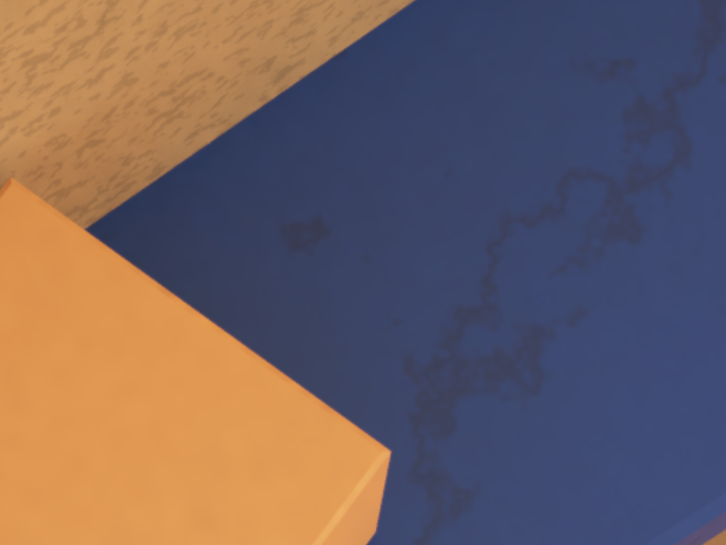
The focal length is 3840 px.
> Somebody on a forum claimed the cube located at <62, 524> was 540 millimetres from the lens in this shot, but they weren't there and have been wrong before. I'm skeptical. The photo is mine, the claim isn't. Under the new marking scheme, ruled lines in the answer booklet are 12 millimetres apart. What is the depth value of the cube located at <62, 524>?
459 millimetres
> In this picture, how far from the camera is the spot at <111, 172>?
510 millimetres
